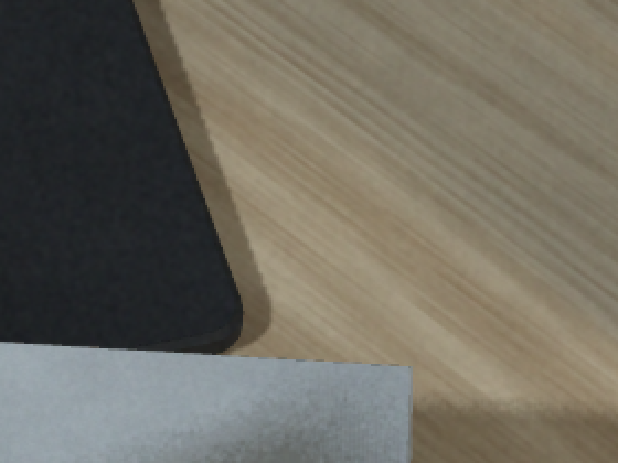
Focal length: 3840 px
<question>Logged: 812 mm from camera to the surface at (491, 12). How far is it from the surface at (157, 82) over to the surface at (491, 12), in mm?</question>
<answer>76 mm</answer>
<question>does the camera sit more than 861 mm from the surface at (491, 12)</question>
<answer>no</answer>
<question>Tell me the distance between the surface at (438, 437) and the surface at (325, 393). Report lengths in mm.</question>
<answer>90 mm</answer>
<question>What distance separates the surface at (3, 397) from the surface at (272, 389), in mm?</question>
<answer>46 mm</answer>
